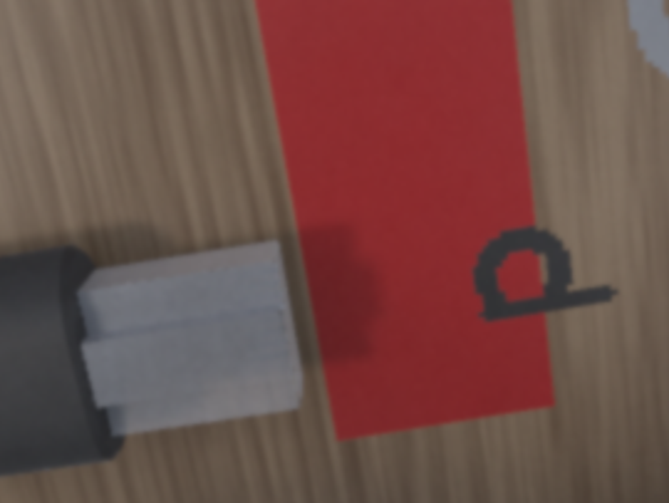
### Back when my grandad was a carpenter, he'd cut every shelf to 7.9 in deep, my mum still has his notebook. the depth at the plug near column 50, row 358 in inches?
Approx. 2.9 in

